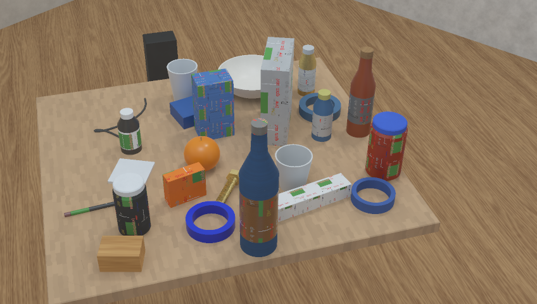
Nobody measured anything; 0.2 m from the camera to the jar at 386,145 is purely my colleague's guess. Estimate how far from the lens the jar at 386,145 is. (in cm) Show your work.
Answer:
Physical size ≈ 7.8 cm
Opposite edges: (369, 143), (404, 148)
Apparent size = √((404 - 369)² + (148 - 143)²) = 35 px
Focal length ≈ 680 px
Depth = focal length × physical size / apparent size = 680 × 7.8 / 35 = 151.5 cm
